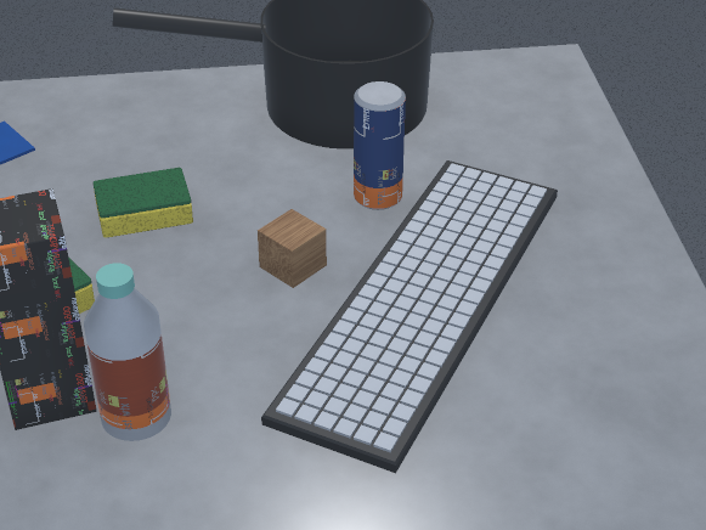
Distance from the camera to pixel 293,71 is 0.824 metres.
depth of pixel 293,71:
0.824 metres
